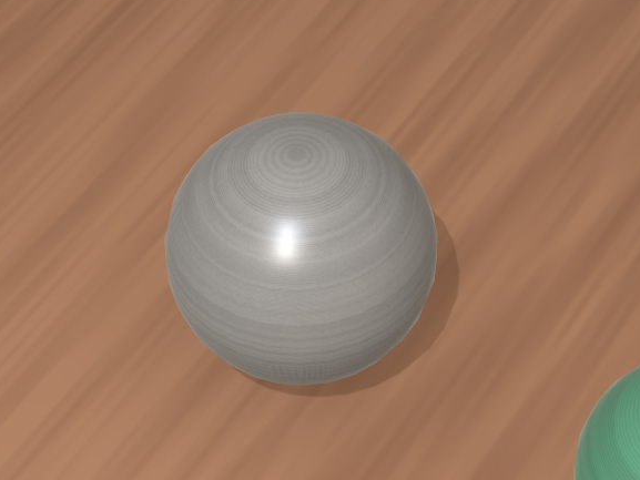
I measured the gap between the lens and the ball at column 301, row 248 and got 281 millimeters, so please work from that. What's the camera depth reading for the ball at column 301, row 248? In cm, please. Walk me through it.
Distance ≈ 28.1 cm, as given
So the depth is 28.1 cm.
